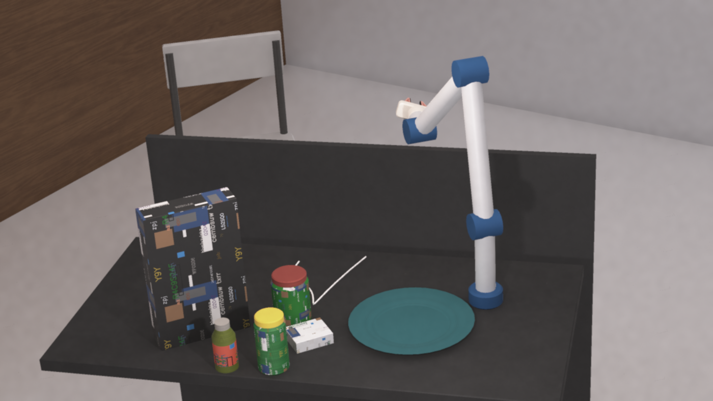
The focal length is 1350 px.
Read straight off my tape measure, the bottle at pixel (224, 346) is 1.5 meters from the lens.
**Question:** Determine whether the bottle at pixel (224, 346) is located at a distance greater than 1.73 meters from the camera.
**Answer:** No

